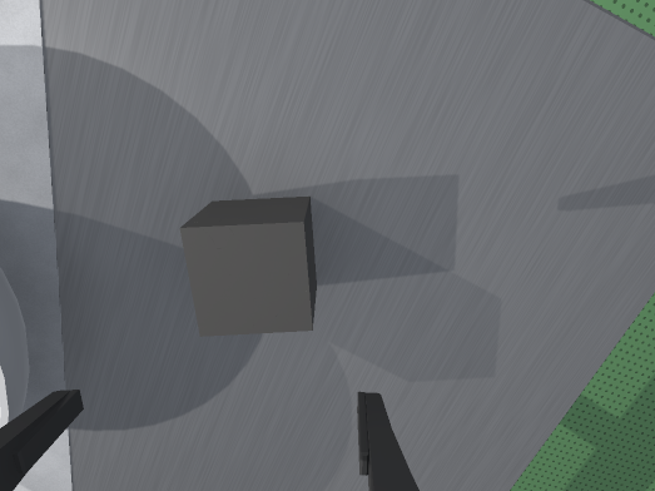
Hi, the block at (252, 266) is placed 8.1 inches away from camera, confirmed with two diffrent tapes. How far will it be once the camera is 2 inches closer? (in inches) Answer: 6.1
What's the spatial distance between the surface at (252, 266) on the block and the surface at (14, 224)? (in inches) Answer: 6
